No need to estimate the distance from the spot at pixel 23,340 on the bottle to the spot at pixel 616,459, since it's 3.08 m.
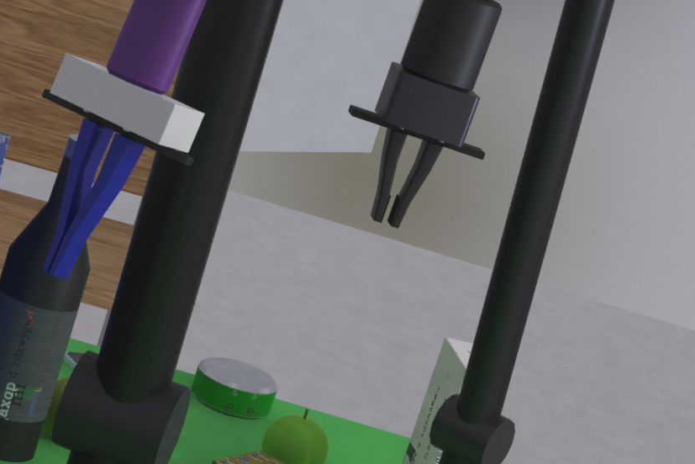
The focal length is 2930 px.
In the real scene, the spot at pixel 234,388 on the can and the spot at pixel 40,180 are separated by 3.31 m, point to point.
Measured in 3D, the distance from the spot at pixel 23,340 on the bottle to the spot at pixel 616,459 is 3.08 m.
